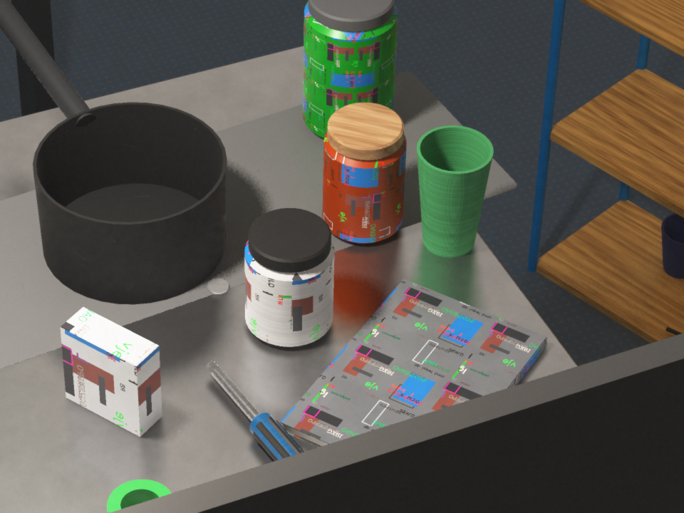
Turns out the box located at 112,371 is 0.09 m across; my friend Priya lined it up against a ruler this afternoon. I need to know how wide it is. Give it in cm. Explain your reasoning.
Actual size = 9.0 cm (your figure)
There's nothing to calculate: the width is 9.0 cm.
